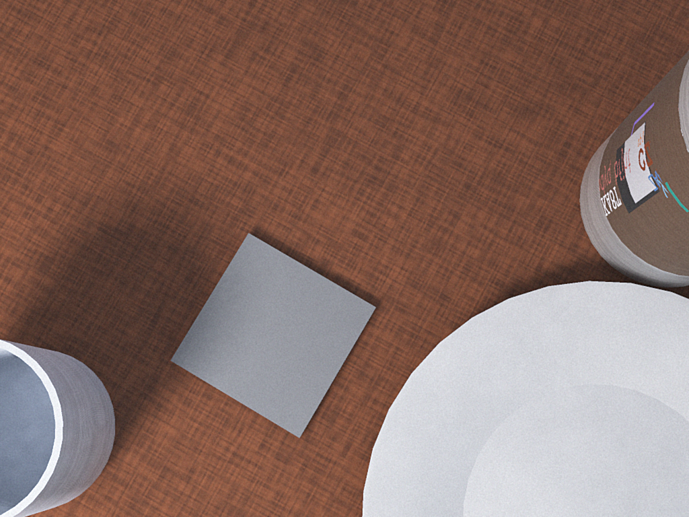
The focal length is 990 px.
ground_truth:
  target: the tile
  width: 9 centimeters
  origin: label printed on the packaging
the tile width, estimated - 9 centimeters
